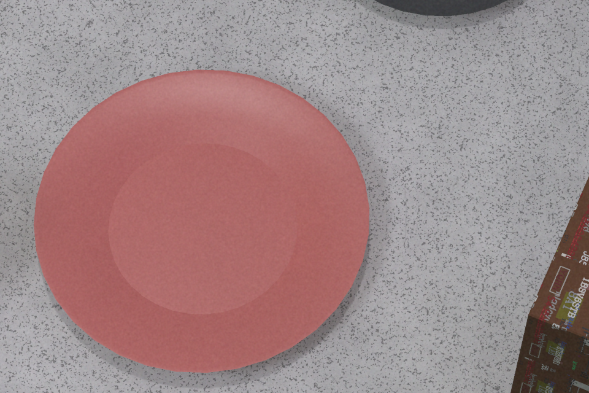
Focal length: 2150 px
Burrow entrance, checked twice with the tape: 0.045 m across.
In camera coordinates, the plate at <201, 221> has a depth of 1.3 m.
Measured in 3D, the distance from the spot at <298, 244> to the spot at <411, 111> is 0.1 m.
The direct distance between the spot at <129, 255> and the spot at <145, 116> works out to 0.1 m.
